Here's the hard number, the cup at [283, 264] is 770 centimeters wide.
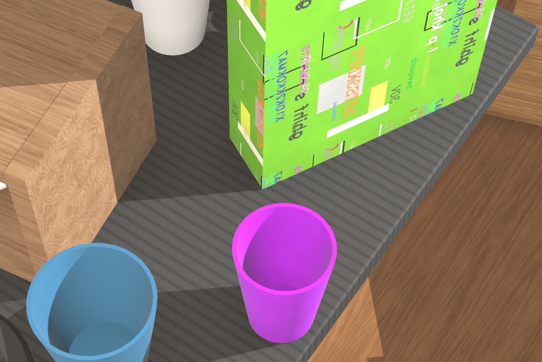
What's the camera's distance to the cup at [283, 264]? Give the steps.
770 centimeters can't be right, so I'll go by the picture.
Real span ~ 6.9 cm
Edges: (232, 253), (325, 288)
Span in pixels = sqrt((325 - 232)**2 + (288 - 253)**2) = 99 px
Focal length ~ 1200 px
Distance from the camera = focal length * real span / span in pixels = 1200 * 6.9 / 99 = 83.6 cm
